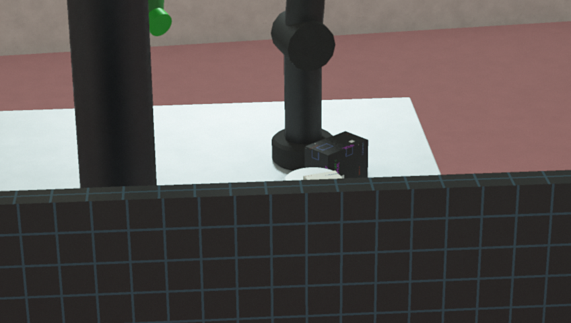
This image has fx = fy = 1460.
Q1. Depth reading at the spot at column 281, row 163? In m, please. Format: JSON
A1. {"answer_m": 2.03}

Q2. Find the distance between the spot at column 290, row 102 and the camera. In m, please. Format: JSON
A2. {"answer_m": 2}

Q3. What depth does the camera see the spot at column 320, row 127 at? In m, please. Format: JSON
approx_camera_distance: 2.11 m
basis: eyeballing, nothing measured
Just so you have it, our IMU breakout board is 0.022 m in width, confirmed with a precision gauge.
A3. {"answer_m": 2.03}

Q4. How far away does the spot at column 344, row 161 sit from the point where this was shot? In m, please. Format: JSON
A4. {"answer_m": 1.87}

